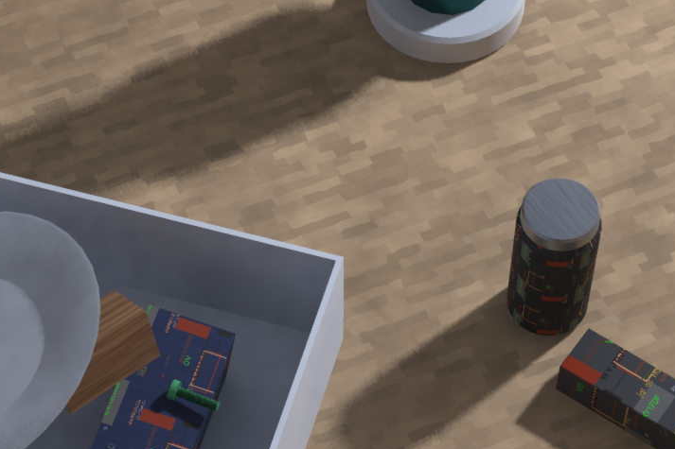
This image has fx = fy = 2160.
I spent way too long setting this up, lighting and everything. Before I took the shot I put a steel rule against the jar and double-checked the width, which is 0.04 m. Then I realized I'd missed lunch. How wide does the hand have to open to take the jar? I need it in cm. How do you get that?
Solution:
Physical size = 4.0 cm (given)
No estimate is needed, so the answer is 4.0 cm.
